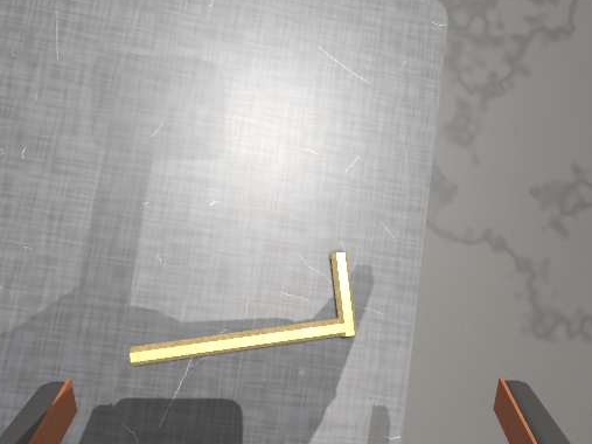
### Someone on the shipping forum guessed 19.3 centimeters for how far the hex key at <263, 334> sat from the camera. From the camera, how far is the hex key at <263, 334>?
I'd say 17.1 centimeters.

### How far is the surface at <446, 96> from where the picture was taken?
Its depth is about 19.1 centimeters.

